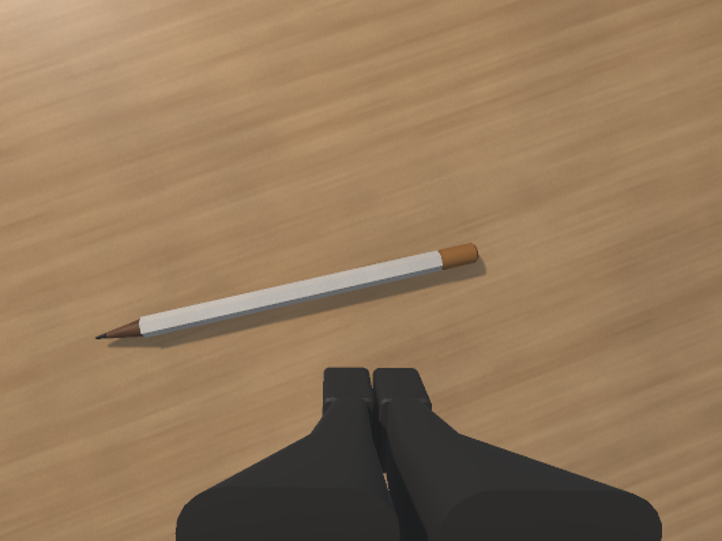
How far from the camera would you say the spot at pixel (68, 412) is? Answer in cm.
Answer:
16.3
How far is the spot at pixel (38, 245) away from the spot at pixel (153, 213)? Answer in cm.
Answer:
4.1
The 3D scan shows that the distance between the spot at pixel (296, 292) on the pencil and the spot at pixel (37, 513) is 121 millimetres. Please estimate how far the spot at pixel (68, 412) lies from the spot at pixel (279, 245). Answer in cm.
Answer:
9.6
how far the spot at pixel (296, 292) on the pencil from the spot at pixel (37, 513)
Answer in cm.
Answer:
12.1
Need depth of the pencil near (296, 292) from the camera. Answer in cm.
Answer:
16.6
